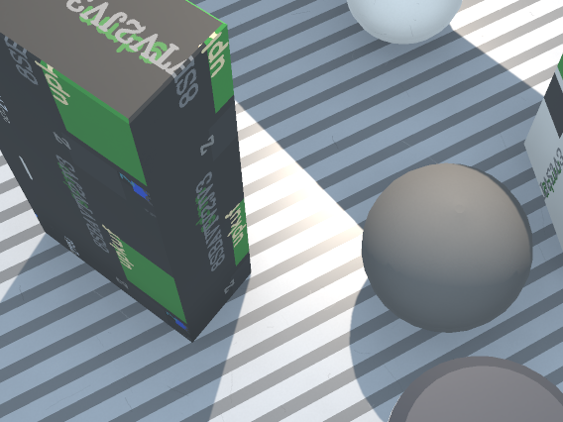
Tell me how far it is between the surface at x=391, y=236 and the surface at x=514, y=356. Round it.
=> 8 centimeters
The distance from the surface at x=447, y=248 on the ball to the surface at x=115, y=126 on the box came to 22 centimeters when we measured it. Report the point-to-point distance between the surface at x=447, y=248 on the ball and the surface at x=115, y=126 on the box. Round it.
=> 22 centimeters
